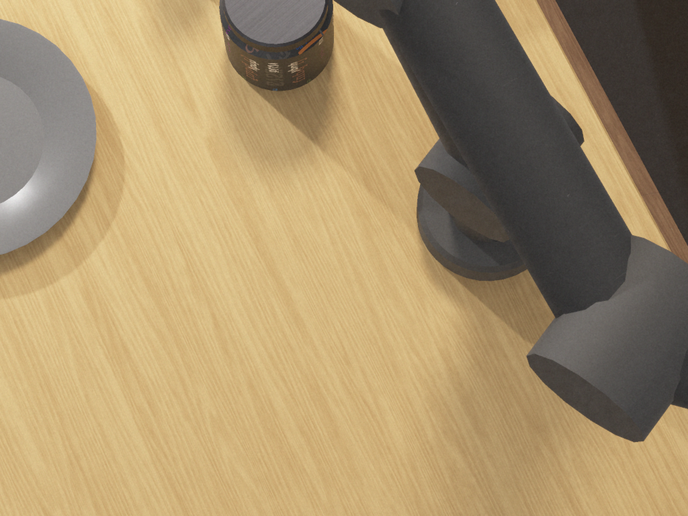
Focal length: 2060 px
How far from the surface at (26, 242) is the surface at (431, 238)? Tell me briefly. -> I get 1 foot.
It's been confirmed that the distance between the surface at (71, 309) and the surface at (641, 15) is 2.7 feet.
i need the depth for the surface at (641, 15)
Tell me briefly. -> The camera is 6.9 feet from the surface at (641, 15).
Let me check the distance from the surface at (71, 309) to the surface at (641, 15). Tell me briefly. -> You said it's 2.7 feet.
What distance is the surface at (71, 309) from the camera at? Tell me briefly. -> The depth is 5 feet.
